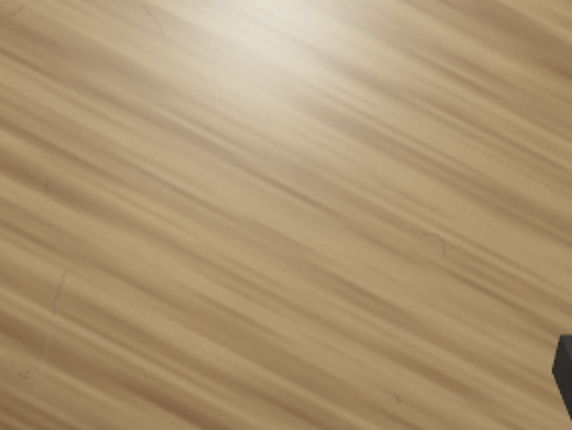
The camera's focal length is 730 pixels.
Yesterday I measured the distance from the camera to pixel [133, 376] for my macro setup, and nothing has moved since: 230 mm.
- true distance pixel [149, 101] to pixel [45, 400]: 99 mm.
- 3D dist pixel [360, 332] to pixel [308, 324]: 17 mm.
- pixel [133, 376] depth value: 230 mm.
